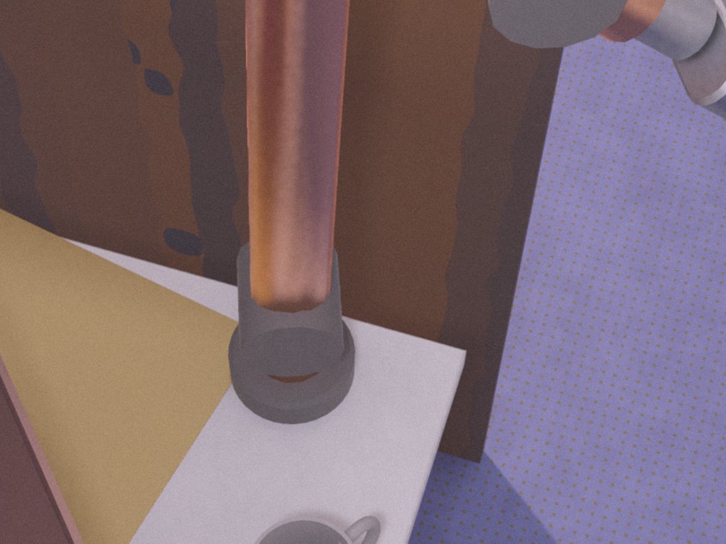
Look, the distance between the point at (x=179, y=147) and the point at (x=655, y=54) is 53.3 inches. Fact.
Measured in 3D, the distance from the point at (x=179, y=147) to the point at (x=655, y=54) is 53.3 inches.
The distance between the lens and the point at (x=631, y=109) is 121 inches.
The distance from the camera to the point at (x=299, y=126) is 49.6 inches.
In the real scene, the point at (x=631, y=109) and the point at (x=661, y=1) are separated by 75 inches, point to point.
